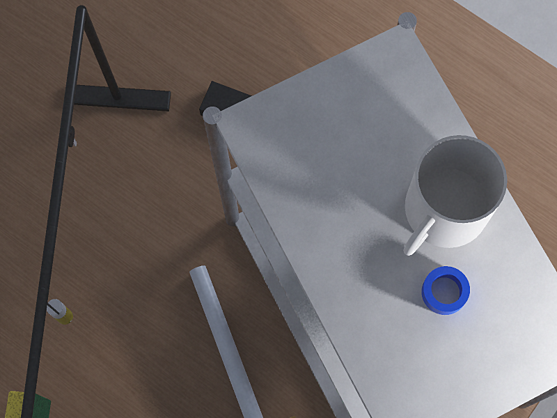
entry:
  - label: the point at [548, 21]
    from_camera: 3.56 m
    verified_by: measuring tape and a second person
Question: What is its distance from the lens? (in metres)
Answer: 3.56 m.

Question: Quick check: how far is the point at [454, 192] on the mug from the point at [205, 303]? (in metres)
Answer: 0.73 m.

